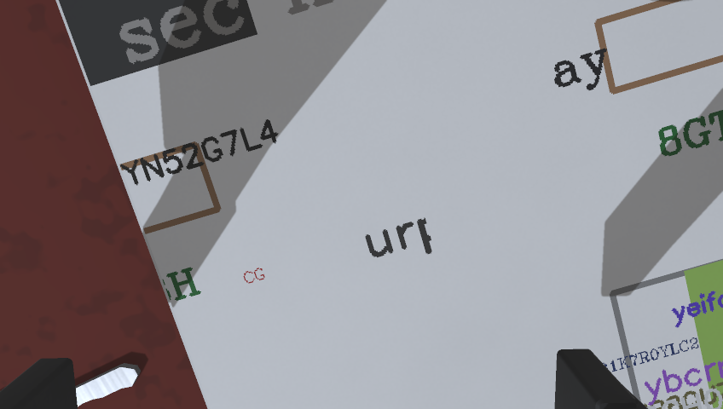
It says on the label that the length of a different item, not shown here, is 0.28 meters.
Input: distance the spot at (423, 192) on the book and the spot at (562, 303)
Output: About 0.042 meters.
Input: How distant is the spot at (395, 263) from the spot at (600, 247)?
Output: About 0.048 meters.
